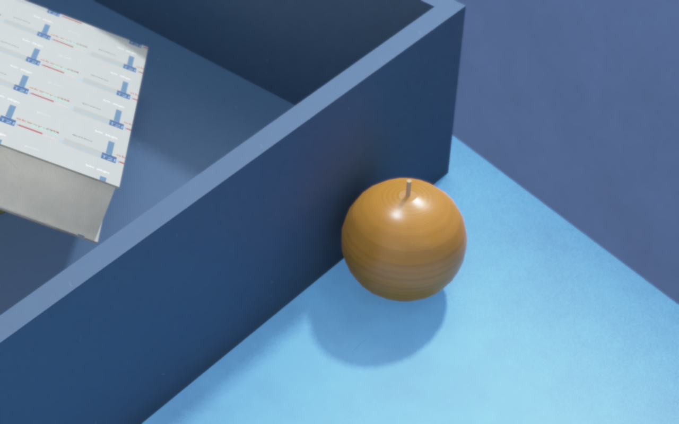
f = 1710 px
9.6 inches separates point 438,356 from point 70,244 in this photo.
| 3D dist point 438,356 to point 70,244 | 9.6 inches. |
